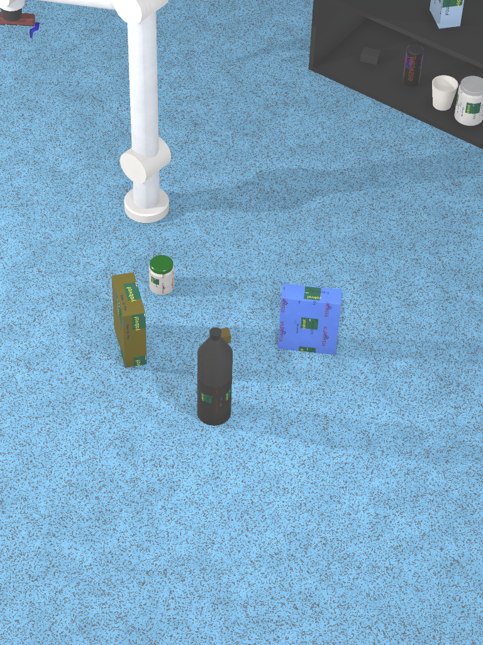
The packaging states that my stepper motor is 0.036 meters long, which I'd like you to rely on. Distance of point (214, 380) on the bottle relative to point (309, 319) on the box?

around 0.36 meters

